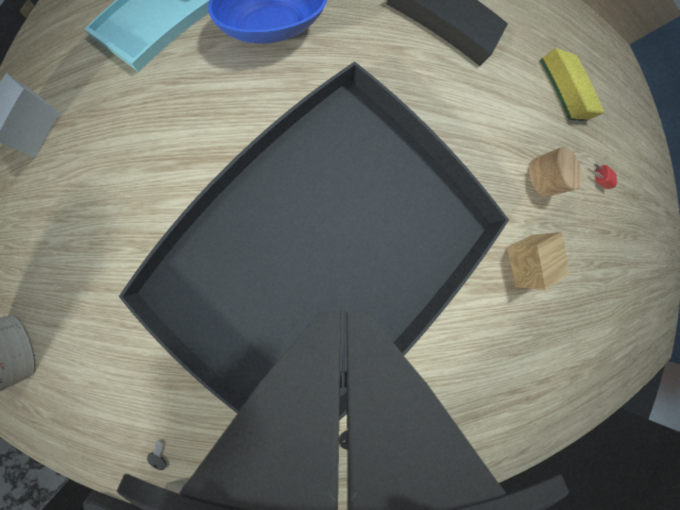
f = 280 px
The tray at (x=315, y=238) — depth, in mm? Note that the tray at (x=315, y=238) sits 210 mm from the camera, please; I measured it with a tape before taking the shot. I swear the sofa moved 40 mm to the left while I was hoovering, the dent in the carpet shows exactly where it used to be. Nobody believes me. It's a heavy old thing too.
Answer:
210
